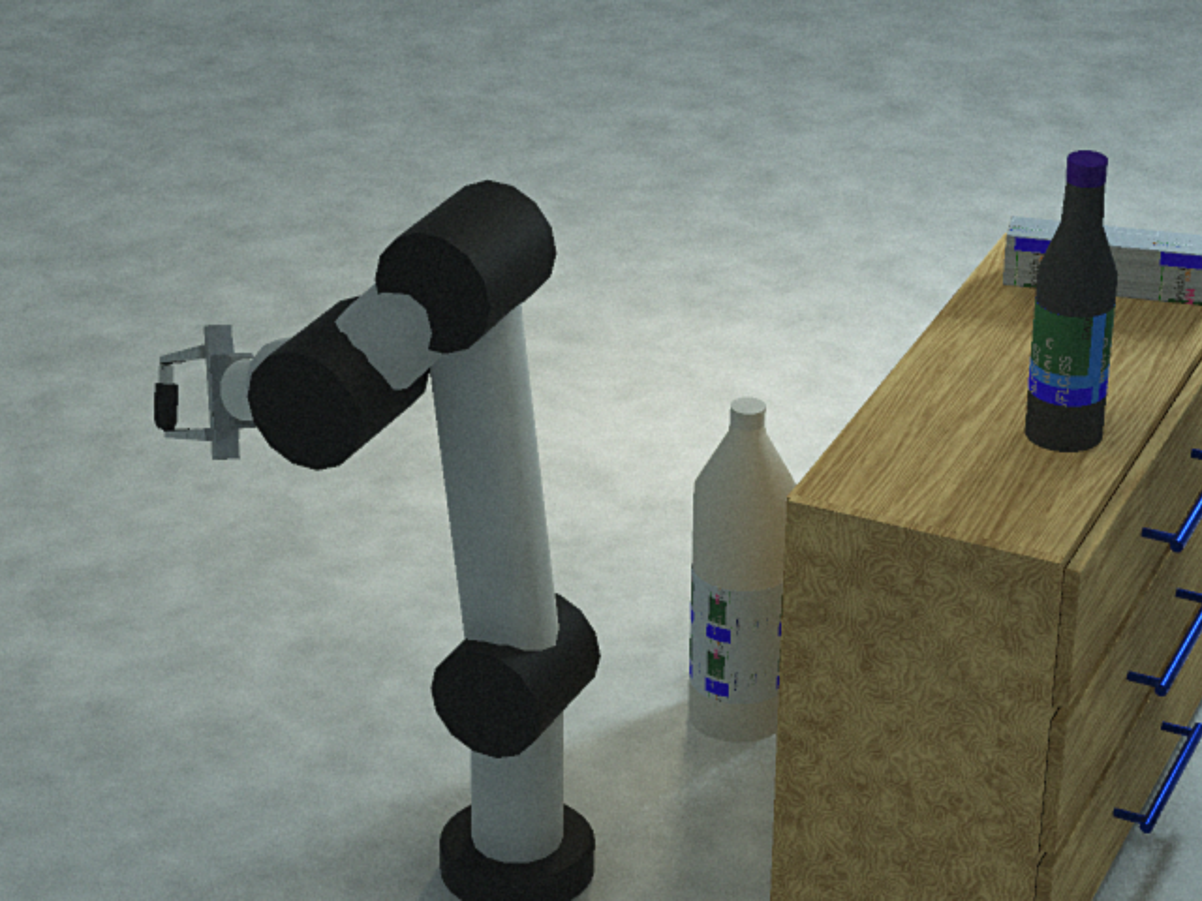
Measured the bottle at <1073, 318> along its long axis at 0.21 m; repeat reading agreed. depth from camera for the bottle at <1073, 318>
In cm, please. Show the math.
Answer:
Real size ≈ 21.0 cm (your figure)
Edge pixels: (1062, 451), (1087, 150)
Apparent size = √((1087 − 1062)² + (451 − 150)²) = 302 px
Focal length ≈ 3300 px
Depth = focal length × real size / apparent size = 3300 × 21.0 / 302 = 229.5 cm
